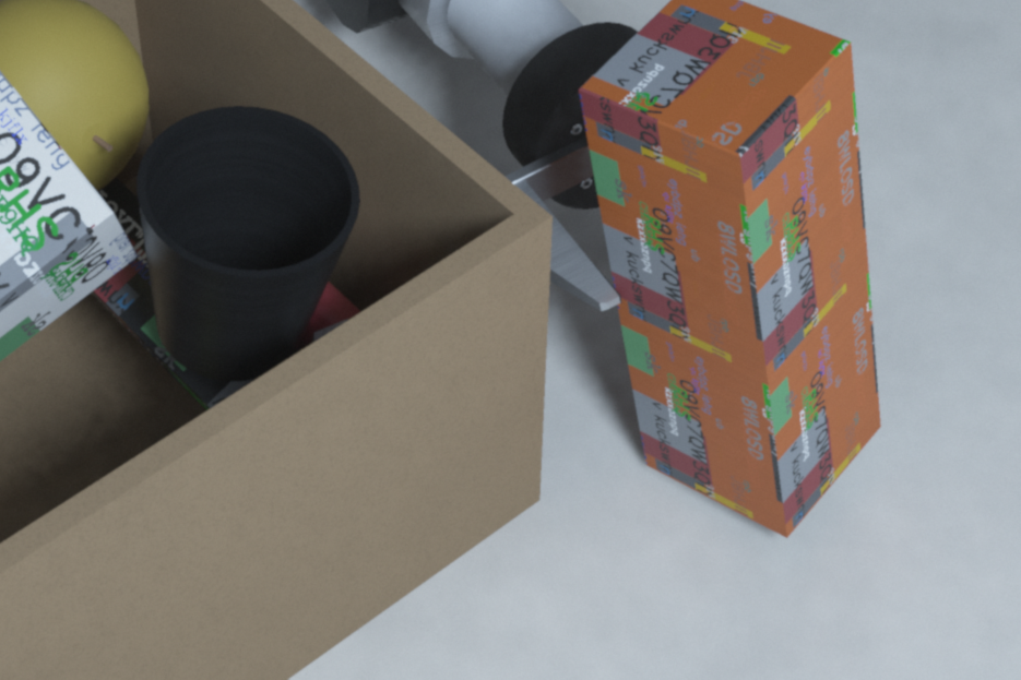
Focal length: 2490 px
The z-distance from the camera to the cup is 938 mm.
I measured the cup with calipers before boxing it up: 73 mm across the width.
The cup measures 73 mm across.
